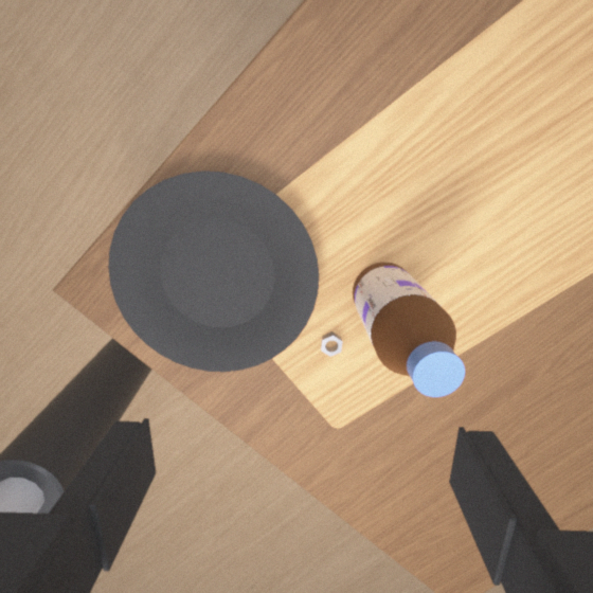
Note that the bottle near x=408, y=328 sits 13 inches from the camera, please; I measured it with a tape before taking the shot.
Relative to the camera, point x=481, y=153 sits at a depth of 17.1 inches.
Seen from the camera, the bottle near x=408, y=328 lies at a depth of 13 inches.
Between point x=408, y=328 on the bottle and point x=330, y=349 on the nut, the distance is 7.3 inches.
